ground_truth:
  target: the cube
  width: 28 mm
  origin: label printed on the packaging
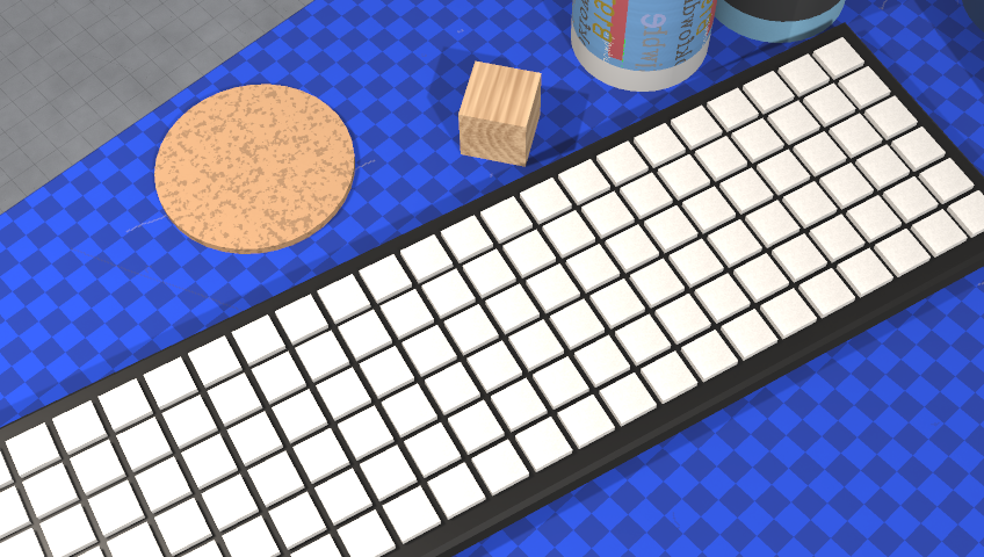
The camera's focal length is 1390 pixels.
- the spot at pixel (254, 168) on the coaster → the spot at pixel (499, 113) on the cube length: 90 mm
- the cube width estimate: 28 mm
